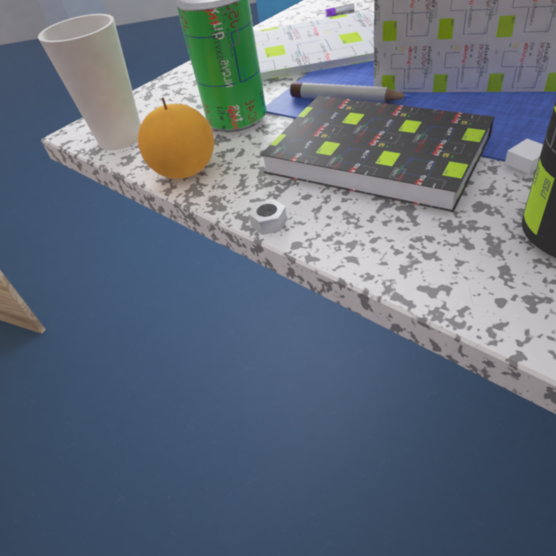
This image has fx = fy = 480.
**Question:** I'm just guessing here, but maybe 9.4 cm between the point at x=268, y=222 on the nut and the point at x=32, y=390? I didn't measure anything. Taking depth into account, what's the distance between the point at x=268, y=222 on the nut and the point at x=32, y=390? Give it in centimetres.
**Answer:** about 99.8 cm

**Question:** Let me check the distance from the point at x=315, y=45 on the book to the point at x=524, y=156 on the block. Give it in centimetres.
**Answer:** about 34 cm

